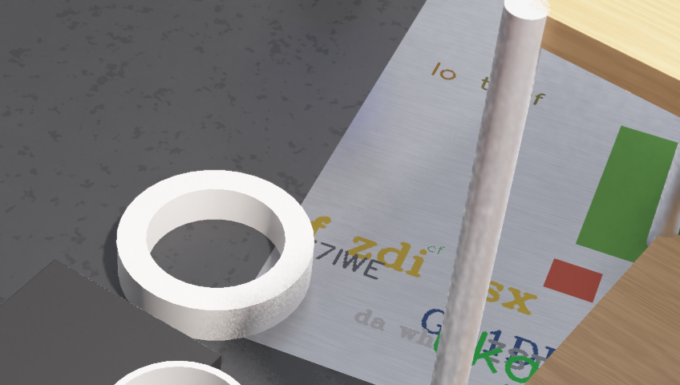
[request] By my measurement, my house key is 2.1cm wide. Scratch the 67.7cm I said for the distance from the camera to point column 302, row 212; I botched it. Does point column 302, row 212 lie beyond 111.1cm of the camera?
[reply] no
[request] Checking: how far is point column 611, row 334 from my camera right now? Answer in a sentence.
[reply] Point column 611, row 334 sits about 75.3cm away.
